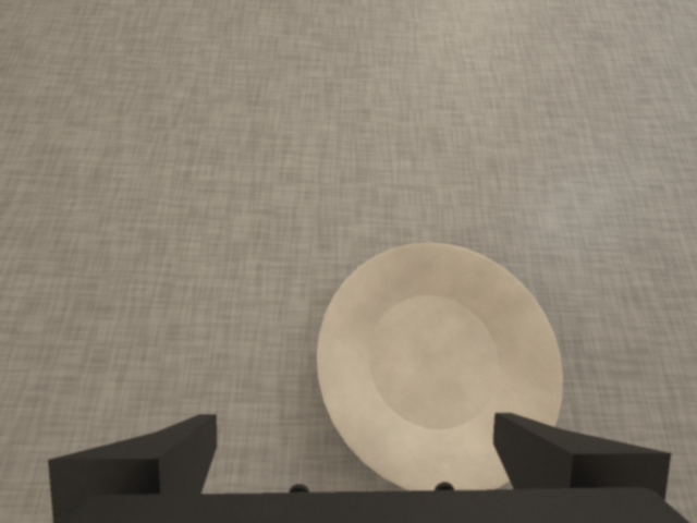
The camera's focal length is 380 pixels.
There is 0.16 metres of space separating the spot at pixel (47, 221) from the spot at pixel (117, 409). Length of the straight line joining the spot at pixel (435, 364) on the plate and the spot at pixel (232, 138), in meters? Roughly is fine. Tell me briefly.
0.25 metres

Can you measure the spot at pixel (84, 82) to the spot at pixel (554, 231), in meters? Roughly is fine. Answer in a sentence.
It comes to 0.44 metres.

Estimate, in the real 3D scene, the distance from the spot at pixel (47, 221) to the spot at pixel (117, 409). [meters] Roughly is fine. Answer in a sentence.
It's 0.16 metres.

